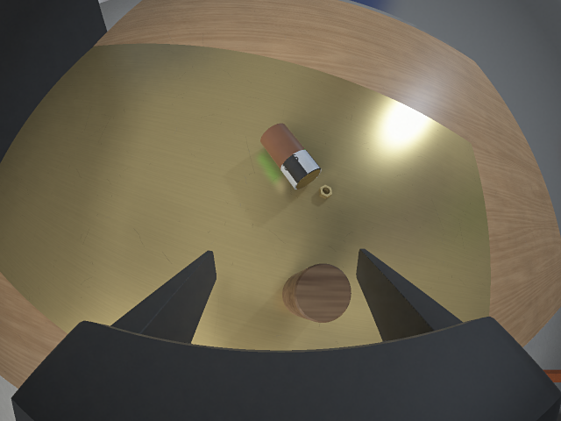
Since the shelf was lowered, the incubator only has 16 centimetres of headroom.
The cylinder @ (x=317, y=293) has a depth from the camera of 11.9 centimetres.
